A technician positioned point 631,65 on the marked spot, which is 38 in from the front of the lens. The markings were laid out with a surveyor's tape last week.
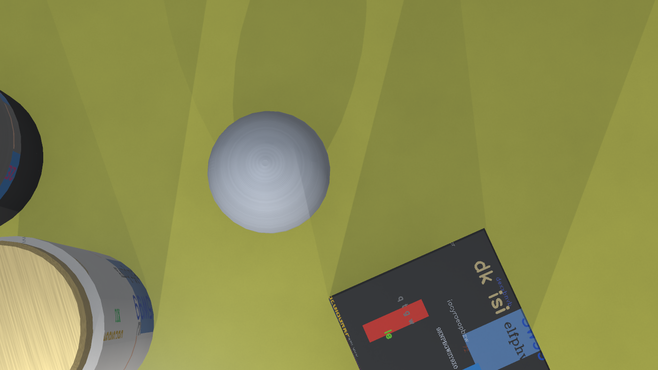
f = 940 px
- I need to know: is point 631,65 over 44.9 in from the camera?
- No
